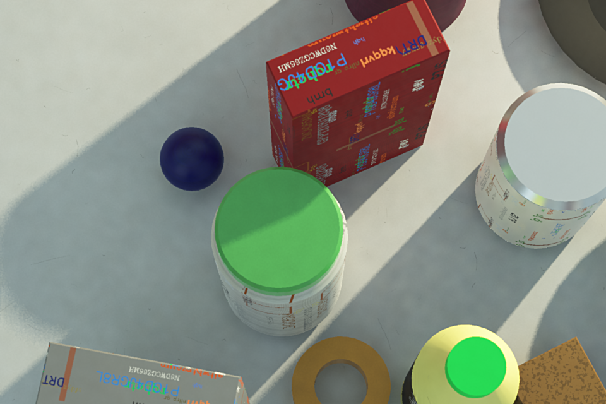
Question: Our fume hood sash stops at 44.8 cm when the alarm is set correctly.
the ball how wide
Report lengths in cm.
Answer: Close to 3.9 cm.

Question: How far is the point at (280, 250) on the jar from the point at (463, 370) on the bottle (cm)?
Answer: Estimated: 11.3 cm.

